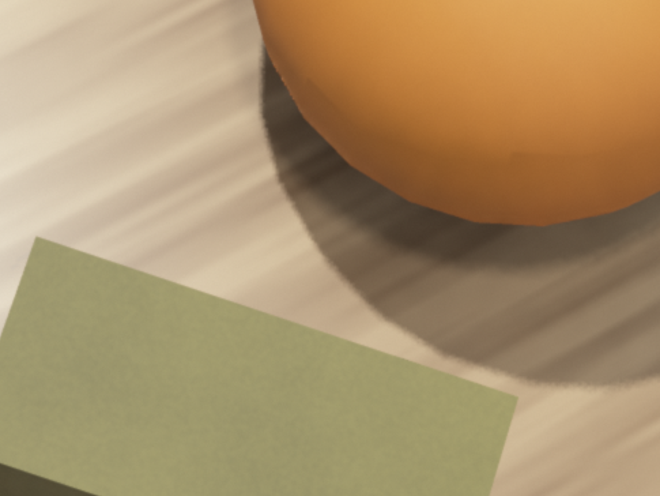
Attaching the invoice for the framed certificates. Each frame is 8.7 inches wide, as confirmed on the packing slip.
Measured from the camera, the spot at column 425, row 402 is 17 inches away.
